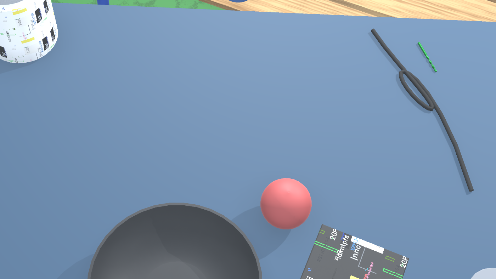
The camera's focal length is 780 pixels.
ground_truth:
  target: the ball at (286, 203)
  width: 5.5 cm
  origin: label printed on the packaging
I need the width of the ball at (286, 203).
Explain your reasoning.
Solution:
Actual span ≈ 5.5 cm (given)
No estimate is needed, so the answer is 5.5 cm.
